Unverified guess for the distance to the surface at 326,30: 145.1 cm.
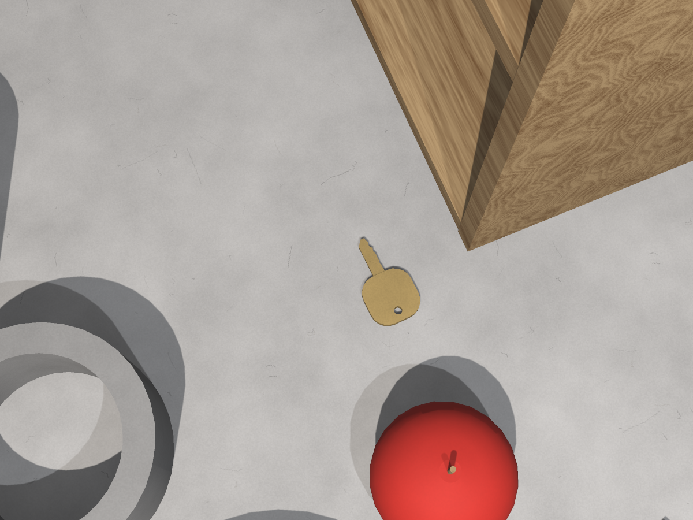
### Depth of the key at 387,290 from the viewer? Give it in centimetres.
47.7

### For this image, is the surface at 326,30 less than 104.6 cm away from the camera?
yes

